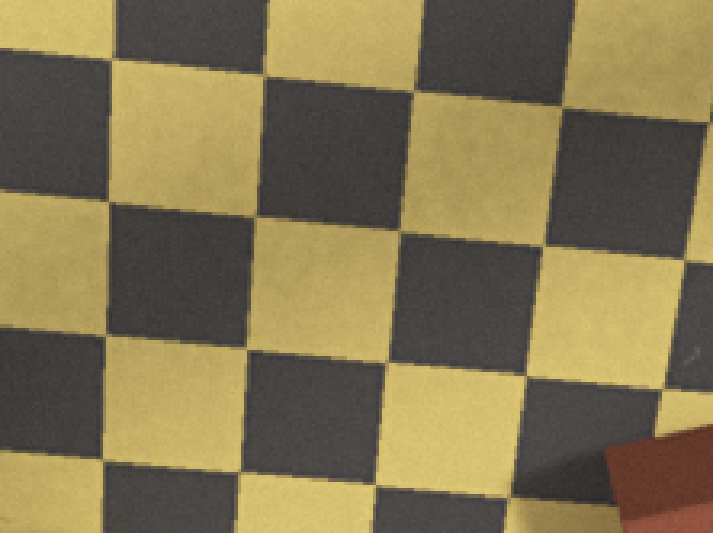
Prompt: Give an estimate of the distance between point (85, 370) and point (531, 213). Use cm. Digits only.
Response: 11.3

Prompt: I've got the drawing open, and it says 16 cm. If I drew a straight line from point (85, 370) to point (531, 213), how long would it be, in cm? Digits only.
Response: 16

